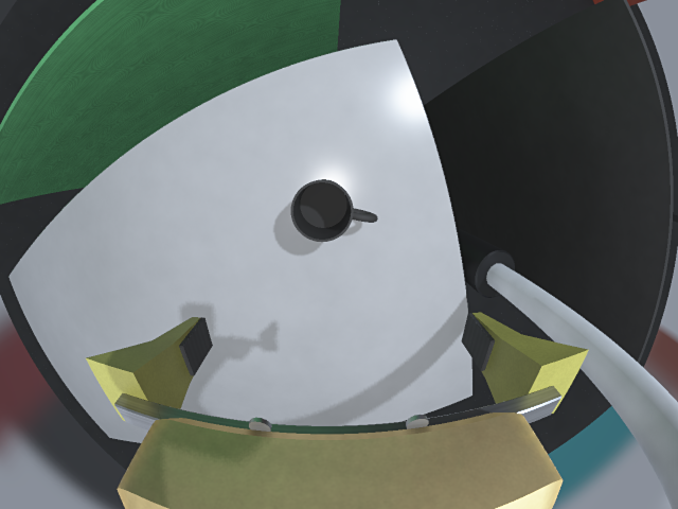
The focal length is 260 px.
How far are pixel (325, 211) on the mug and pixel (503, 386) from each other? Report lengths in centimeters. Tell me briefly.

About 34cm.

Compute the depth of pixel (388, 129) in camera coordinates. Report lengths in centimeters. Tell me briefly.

Roughly 35.4cm from the viewpoint.

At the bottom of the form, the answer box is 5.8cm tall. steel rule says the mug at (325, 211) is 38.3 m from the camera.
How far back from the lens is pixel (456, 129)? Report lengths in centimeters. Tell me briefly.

84.2cm from the camera.

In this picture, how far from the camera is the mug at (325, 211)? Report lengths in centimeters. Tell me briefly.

About 38.3cm, going by the photo. Is 38.3 m a typo?

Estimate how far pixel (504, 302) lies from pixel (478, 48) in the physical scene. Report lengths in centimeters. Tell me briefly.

About 152.6cm, straight-line.

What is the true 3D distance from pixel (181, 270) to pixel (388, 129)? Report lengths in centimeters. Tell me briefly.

It's about 40.9cm.

